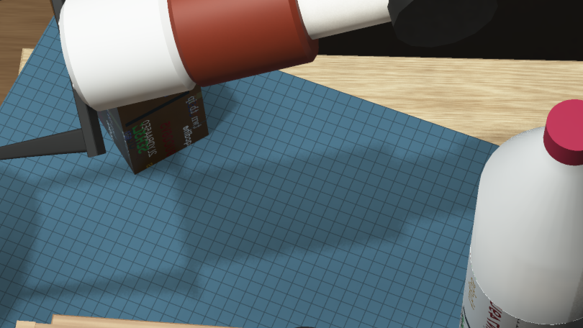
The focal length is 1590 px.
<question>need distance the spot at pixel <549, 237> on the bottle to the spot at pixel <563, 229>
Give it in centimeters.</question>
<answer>0.9 centimeters</answer>
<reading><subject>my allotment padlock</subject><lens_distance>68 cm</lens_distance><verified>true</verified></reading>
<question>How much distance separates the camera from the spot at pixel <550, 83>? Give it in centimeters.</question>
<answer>117.8 centimeters</answer>
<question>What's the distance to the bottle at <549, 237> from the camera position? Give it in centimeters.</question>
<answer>84.3 centimeters</answer>
